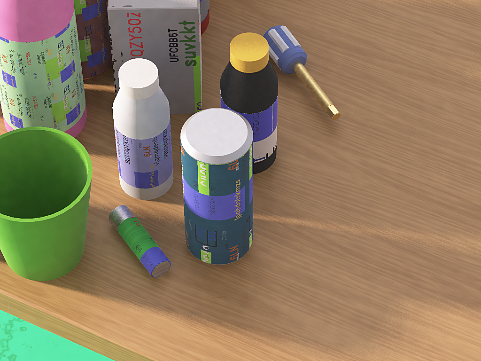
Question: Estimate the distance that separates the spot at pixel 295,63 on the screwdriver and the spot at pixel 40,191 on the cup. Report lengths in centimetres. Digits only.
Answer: 25.2

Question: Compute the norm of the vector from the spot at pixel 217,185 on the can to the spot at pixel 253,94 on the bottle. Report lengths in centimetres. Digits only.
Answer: 10

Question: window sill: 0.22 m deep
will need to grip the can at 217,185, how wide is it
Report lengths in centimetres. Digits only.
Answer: 5.2

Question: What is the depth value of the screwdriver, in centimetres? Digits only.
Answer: 137.7

